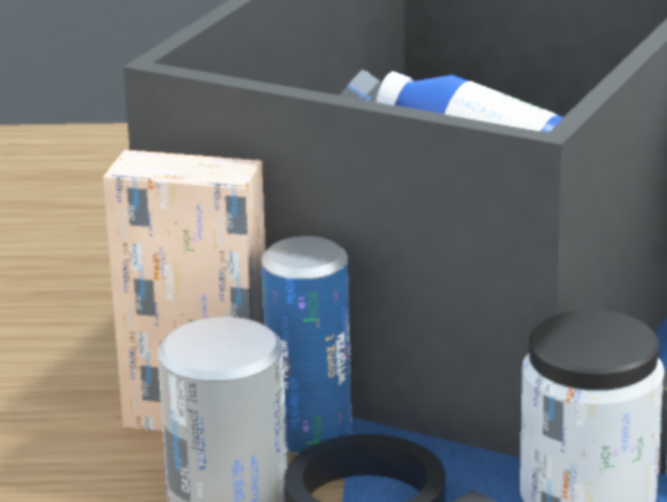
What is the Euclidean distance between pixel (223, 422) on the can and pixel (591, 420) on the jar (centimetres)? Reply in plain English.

Estimated: 21 cm.

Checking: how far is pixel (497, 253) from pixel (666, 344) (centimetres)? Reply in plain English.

I get 23 cm.

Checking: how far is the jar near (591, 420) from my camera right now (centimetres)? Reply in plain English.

About 123 cm from the camera.

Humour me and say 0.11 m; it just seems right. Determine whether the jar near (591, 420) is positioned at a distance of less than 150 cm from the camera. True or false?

True

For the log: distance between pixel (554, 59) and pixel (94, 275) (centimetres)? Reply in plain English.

It's about 39 cm.

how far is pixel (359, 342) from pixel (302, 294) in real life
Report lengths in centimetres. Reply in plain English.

They're about 9 cm apart.

